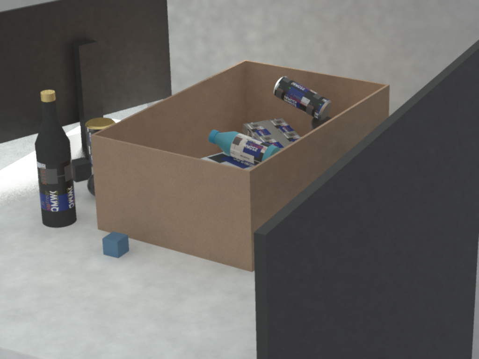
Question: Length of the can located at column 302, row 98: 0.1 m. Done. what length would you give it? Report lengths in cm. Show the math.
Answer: True size ≈ 10.0 cm (from the question)
No estimate is needed, so the answer is 10.0 cm.
